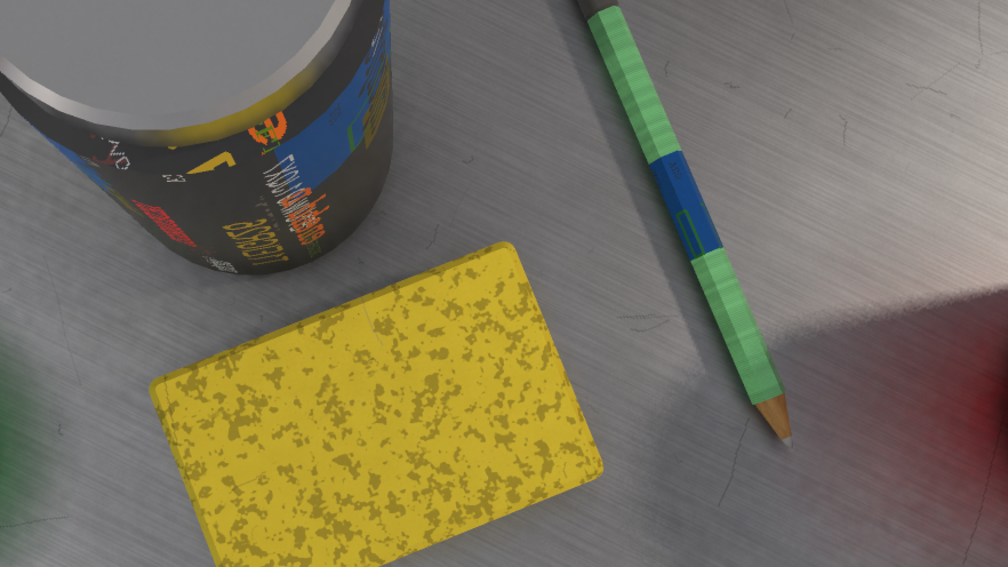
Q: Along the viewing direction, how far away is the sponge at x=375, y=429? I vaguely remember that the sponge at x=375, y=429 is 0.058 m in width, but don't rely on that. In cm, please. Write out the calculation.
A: Real span ≈ 6.4 cm
Edge pixels: (327, 310), (422, 548)
Apparent span = sqrt((422 - 327)^2 + (548 - 310)^2) = 256 px
Focal length ≈ 1250 px
Distance = focal length * real span / apparent span = 1250 * 6.4 / 256 = 31.2 cm
